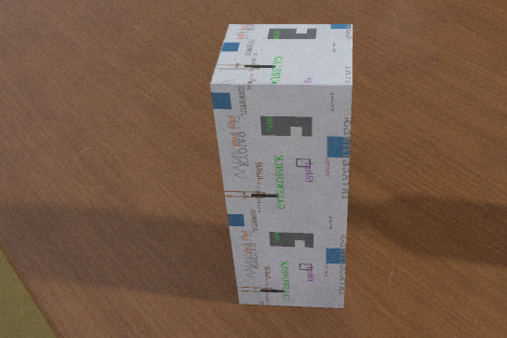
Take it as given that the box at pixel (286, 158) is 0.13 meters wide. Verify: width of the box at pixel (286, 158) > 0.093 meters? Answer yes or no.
yes
